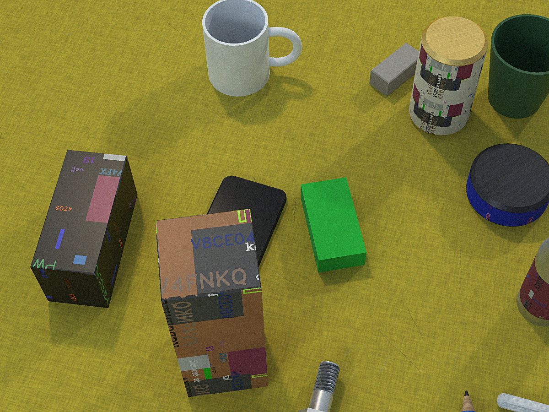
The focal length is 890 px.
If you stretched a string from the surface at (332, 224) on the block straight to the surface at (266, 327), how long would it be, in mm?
122 mm.
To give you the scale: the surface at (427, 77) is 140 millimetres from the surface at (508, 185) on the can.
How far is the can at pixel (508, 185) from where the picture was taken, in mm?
925 mm.
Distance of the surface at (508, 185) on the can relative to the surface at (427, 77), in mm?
140 mm.
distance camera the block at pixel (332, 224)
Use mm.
915 mm.
